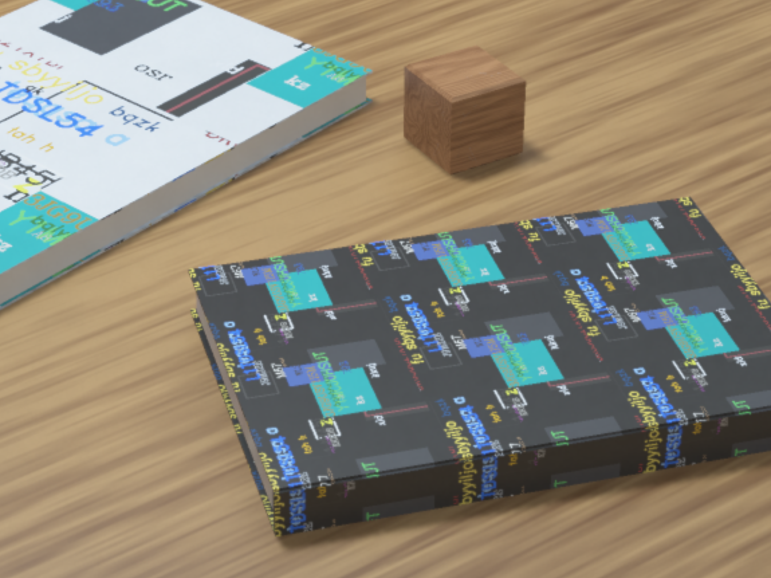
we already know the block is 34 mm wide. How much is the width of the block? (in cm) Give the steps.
Actual span = 3.4 cm (given)
There's nothing to calculate: the width is 3.4 cm.
